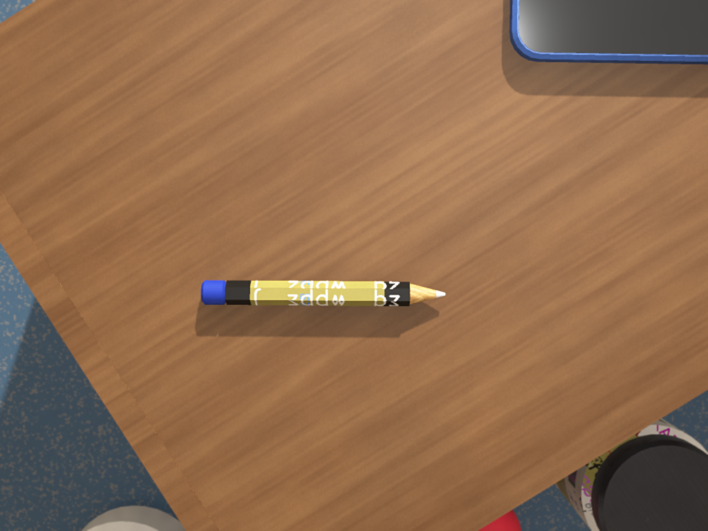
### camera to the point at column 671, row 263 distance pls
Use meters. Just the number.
0.306

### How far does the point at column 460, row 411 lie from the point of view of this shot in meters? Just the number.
0.308

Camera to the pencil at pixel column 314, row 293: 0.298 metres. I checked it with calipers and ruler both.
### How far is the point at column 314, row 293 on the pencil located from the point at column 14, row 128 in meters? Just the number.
0.124

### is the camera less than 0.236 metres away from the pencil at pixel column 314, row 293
No

